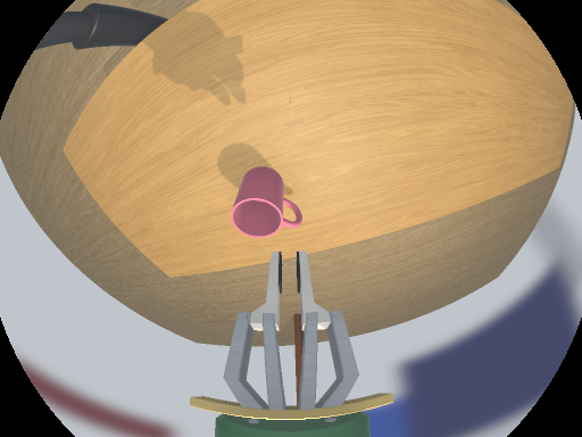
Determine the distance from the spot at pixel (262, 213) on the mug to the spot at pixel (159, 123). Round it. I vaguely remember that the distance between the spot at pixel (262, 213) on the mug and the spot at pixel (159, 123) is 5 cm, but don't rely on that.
In the real scene, the spot at pixel (262, 213) on the mug and the spot at pixel (159, 123) are separated by 23 cm, point to point.
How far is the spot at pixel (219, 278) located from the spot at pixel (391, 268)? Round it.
Taking depth into account, the spot at pixel (219, 278) and the spot at pixel (391, 268) are 168 cm apart.
